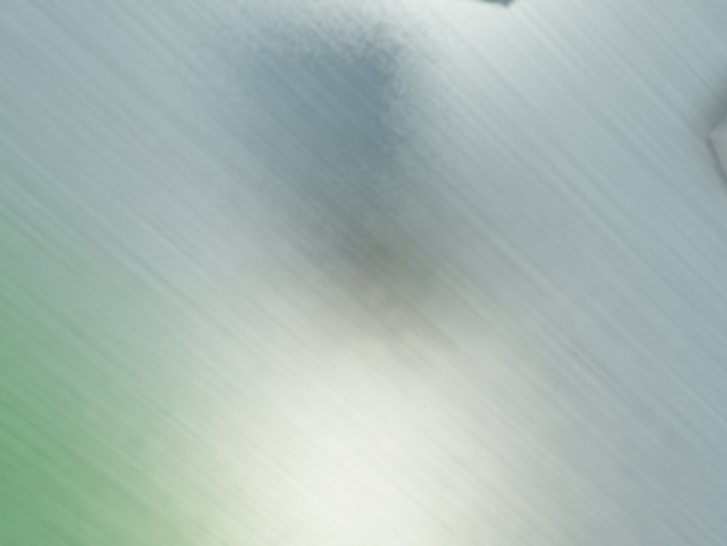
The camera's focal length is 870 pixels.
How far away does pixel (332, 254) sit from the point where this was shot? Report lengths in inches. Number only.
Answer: 6.9
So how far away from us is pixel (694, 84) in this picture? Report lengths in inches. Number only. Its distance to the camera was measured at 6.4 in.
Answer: 6.4
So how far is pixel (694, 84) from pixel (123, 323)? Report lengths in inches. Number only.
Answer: 4.8
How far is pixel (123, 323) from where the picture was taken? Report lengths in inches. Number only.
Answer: 7.1
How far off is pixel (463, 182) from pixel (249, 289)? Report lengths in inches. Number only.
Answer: 1.9
